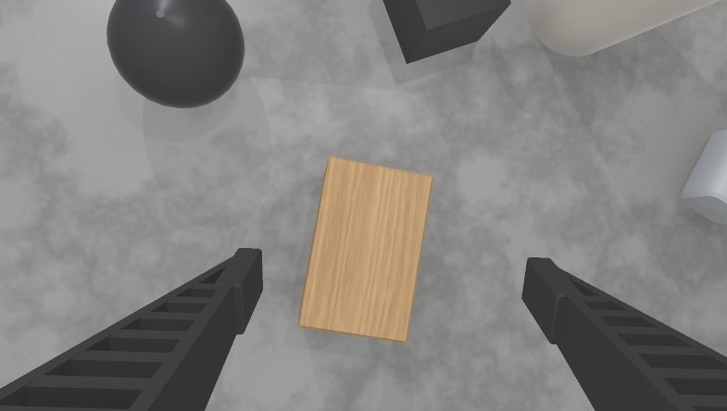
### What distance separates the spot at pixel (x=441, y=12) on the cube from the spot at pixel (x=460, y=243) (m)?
0.119 metres

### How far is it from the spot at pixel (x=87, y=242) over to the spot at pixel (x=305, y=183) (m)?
0.111 metres

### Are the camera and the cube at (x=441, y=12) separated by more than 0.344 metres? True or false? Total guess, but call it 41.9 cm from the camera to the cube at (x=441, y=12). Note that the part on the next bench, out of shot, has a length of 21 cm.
false

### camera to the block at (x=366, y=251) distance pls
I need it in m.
0.213 metres

